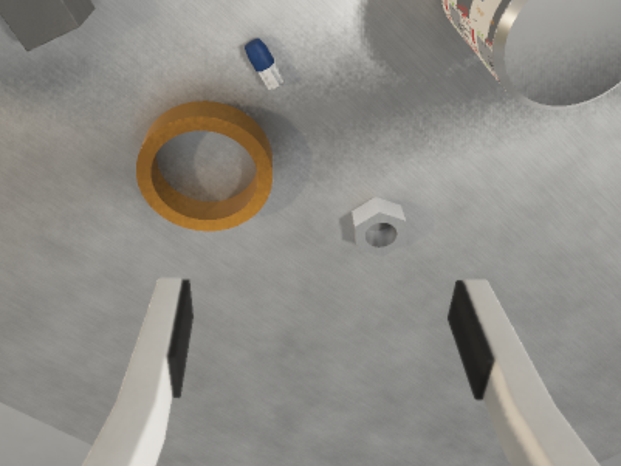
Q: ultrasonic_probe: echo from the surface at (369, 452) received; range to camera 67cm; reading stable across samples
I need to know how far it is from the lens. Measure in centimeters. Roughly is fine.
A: 67
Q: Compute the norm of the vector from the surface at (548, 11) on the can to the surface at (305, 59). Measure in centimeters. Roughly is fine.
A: 16
